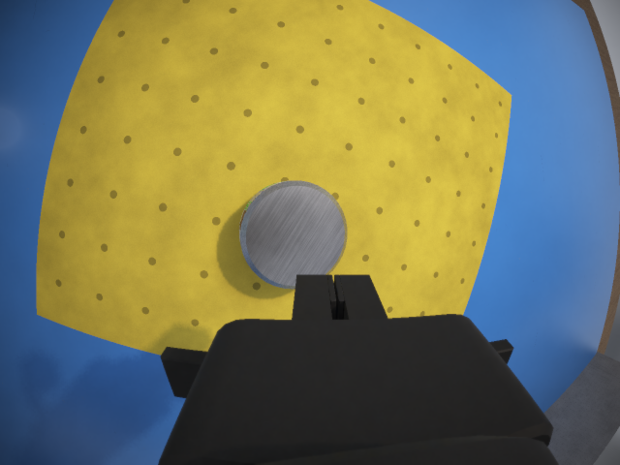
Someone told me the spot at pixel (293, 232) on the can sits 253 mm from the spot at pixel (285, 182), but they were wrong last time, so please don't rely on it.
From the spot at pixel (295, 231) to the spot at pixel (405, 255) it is 132 mm.
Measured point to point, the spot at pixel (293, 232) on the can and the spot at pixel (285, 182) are 38 mm apart.
